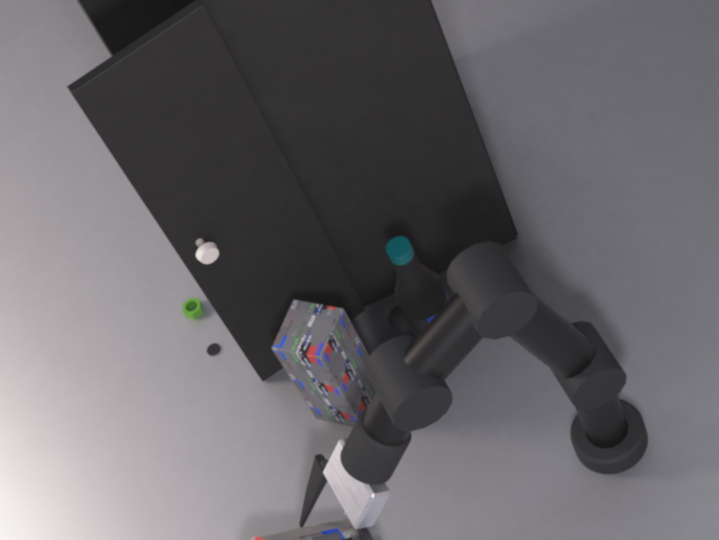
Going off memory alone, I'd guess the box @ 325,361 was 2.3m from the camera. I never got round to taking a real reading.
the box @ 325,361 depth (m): 2
